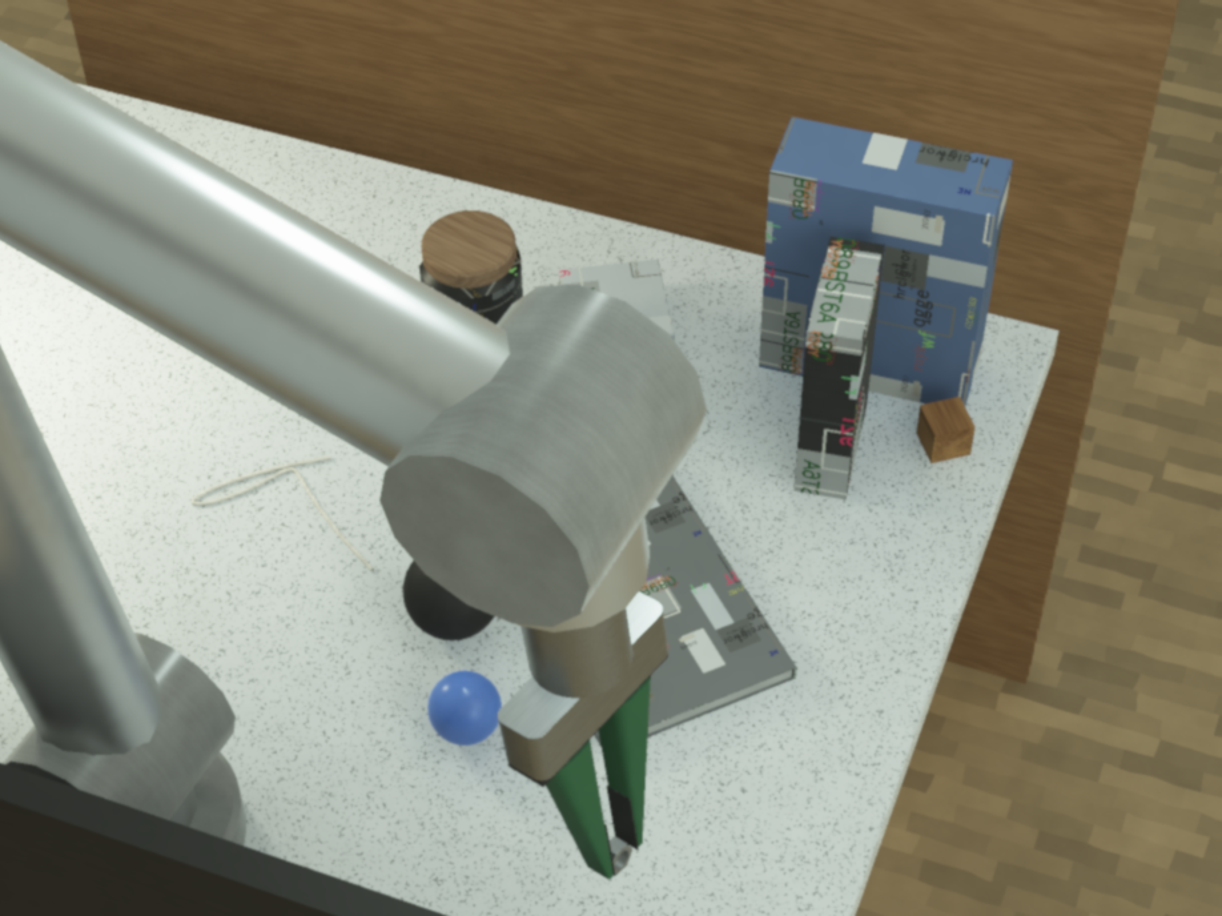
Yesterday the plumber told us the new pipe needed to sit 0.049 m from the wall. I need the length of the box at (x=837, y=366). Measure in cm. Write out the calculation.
Distance from the camera: about 159.1 cm
Endpoints: (822, 494), (851, 240)
Size in pixels = sqrt((851 - 822)^2 + (494 - 240)^2) = 256 px
Focal length: about 2320 px
True size = distance from the camera * size in pixels / focal length = 159.1 * 256 / 2320 = 17.6 cm
